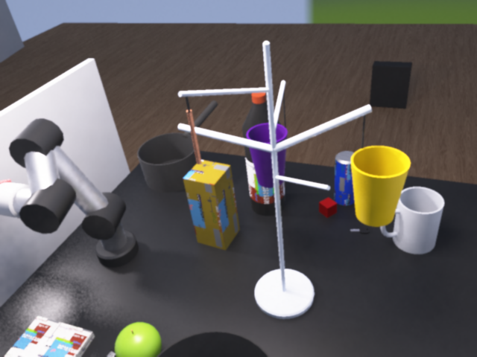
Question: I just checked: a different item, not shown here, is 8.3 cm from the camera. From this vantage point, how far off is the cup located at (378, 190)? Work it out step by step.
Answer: Real size ≈ 12.8 cm
Edges: (380, 146), (380, 226)
Apparent size = 226 - 146 = 80 px
Focal length ≈ 430 px
Depth = focal length × real size / apparent size = 430 × 12.8 / 80 = 68.8 cm
